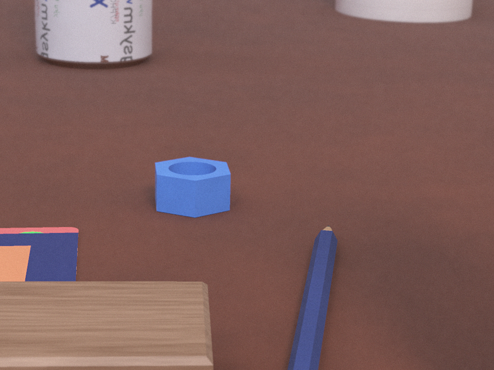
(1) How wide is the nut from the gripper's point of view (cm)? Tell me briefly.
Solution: About 2.6cm.
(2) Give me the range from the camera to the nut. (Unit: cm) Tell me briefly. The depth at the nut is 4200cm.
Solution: About 38cm, going by the photo. Is 4200cm a typo?
